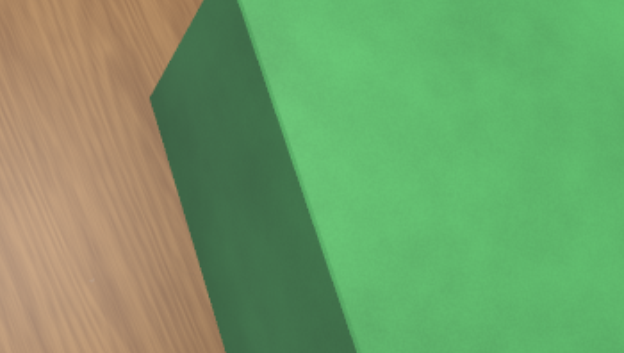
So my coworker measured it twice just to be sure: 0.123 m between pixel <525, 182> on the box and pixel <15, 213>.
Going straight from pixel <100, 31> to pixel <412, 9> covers 0.093 m.
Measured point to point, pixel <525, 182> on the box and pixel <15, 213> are 0.123 m apart.
